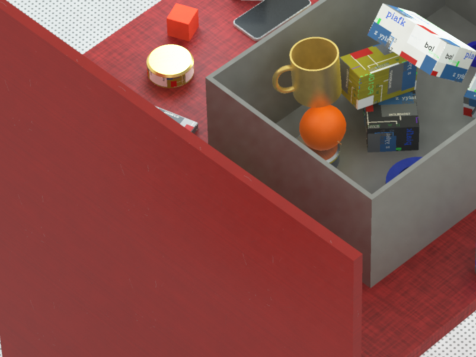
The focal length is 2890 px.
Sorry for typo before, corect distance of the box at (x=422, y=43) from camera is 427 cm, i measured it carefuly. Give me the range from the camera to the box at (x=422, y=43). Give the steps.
Distance from the camera = 427.0 cm, as given
Answer: 427.0 cm
